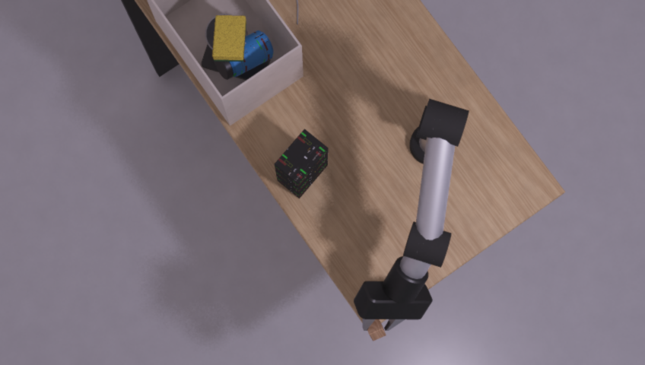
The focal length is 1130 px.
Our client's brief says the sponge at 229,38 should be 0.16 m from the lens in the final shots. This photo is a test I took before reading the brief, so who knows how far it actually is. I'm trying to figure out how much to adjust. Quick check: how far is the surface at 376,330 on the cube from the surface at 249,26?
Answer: 0.77 m.
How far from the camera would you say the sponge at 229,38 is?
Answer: 2.37 m.
